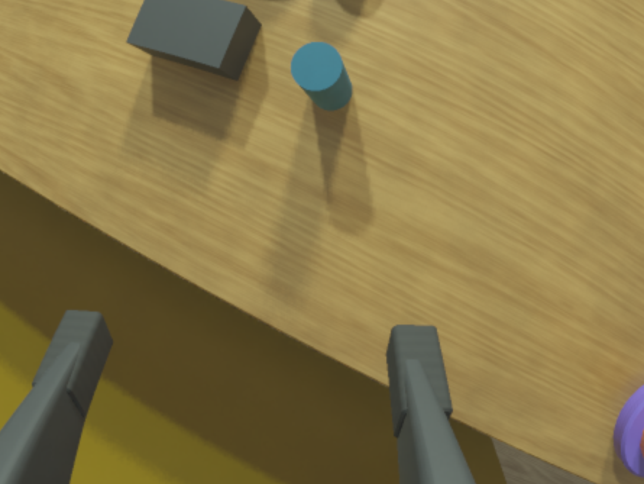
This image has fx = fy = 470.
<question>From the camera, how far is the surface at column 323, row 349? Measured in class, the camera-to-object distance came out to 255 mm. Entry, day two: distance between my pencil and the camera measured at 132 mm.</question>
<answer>255 mm</answer>
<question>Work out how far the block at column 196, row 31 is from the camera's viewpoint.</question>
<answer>220 mm</answer>
